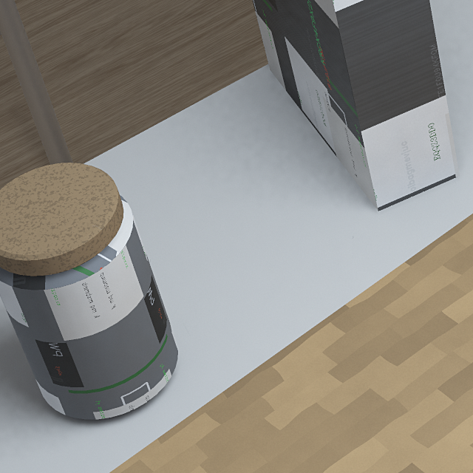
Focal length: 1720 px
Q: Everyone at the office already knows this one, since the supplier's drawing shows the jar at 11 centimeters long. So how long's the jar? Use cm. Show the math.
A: True size = 11.0 cm, as given
So the length is 11.0 cm.
